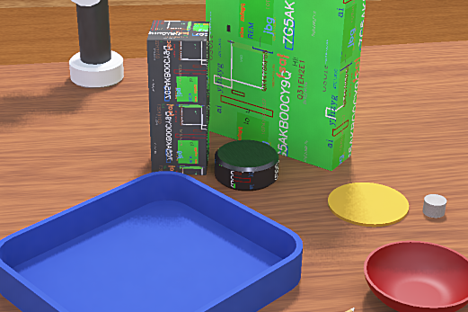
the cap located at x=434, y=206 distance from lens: 112.4 cm
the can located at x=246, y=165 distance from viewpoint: 117.4 cm
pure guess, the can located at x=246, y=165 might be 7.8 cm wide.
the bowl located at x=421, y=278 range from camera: 101.9 cm
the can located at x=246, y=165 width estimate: 8.2 cm
